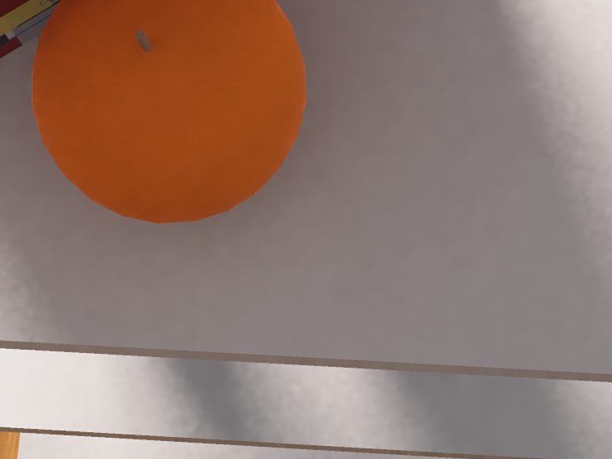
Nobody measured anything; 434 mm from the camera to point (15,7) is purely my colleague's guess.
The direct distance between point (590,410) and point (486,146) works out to 203 mm.
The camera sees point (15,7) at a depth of 594 mm.
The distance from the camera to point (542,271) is 588 mm.
